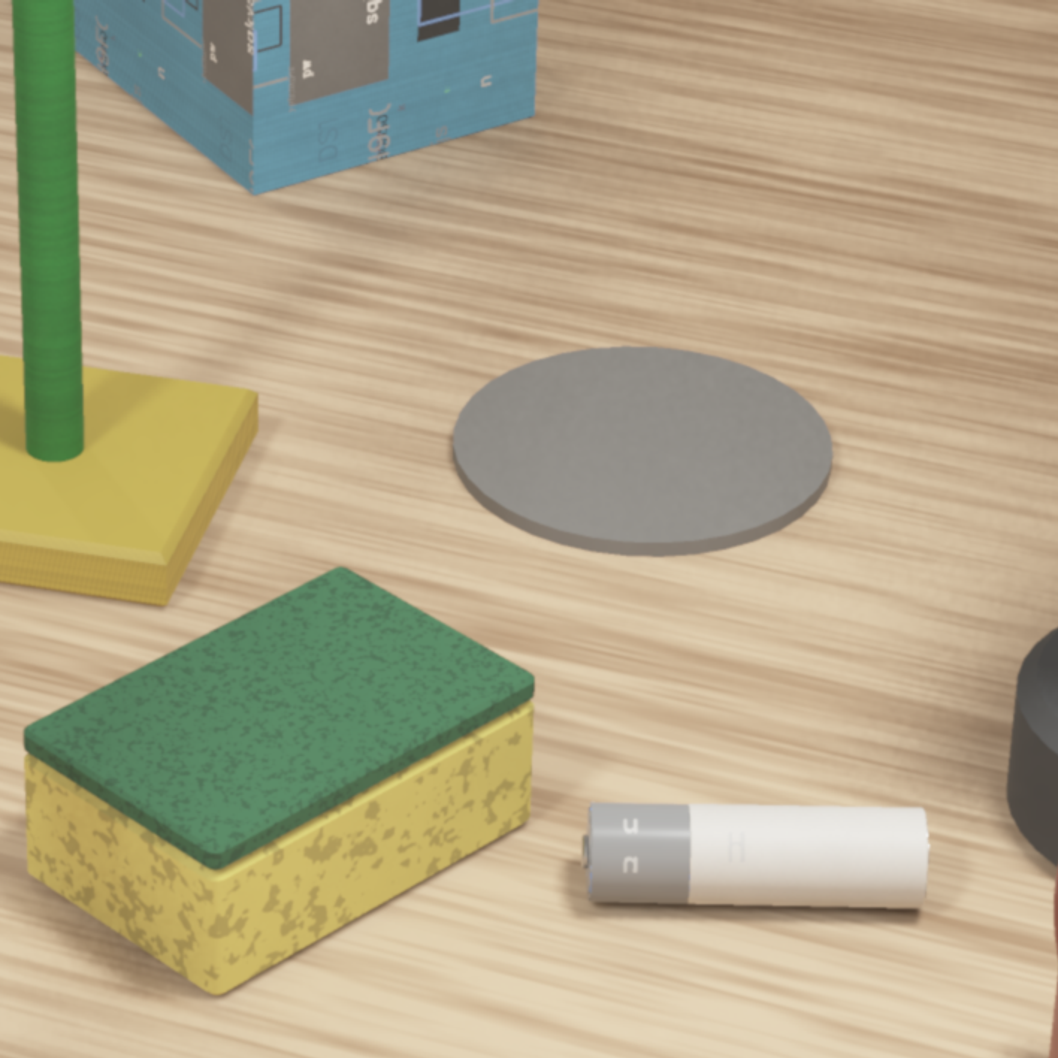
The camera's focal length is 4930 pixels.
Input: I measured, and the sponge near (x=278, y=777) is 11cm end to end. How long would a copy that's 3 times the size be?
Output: That comes to 33cm.
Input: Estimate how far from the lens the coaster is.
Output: It's 120.7cm away.
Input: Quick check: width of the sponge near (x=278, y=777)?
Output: 7.2cm
